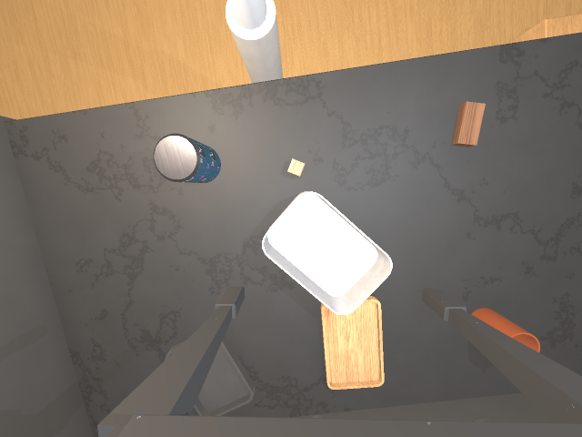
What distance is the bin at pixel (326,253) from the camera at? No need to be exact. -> Roughly 49 cm.
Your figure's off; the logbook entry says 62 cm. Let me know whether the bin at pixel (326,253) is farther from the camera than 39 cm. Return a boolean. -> True
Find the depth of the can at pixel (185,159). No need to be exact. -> Roughly 46 cm.
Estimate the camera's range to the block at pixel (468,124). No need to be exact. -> Roughly 55 cm.
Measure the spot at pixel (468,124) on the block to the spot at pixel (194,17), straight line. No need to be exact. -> Roughly 190 cm.
